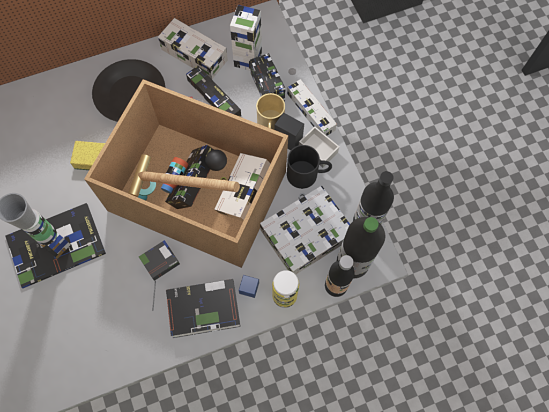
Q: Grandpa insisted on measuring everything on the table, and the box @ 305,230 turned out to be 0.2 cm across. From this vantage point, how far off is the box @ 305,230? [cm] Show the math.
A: 0.2 cm can't be right, so I'll go by the picture.
True size ≈ 20.2 cm
Endpoints: (274, 251), (339, 209)
Size in the image = √((339 - 274)² + (251 - 209)²) = 77 px
Focal length ≈ 600 px
Depth = focal length × true size / size in the image = 600 × 20.2 / 77 = 157.4 cm
